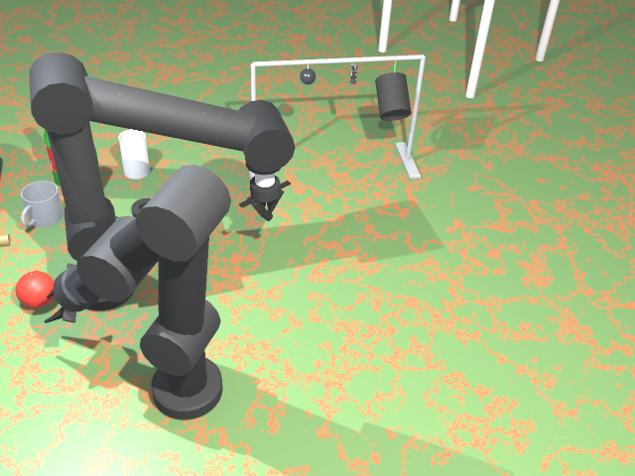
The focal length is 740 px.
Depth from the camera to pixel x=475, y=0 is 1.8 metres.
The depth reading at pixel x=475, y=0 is 1.8 metres.
